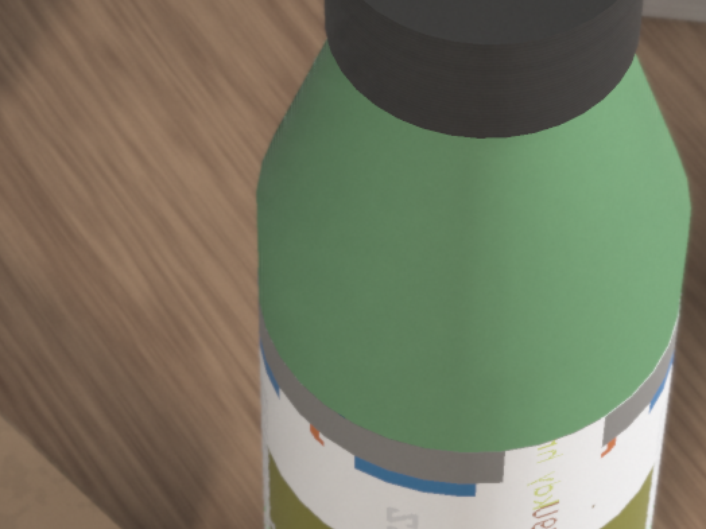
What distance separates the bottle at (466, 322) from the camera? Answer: 12.9 inches.
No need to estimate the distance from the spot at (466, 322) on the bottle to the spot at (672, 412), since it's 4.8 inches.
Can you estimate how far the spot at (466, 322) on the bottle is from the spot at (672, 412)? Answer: 4.8 inches.
